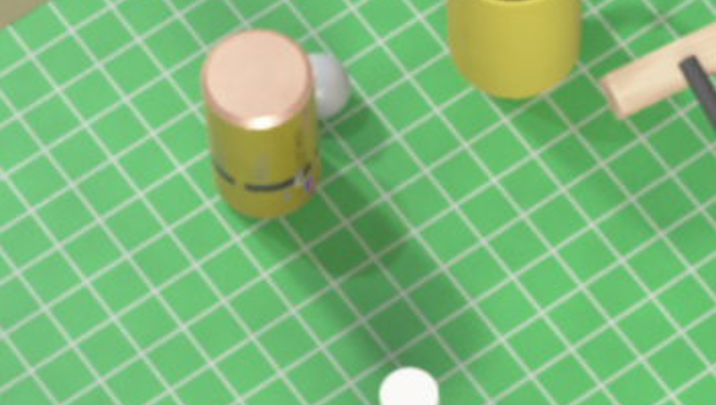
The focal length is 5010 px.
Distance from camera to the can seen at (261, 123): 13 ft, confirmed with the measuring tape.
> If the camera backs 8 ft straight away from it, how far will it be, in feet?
21 ft.
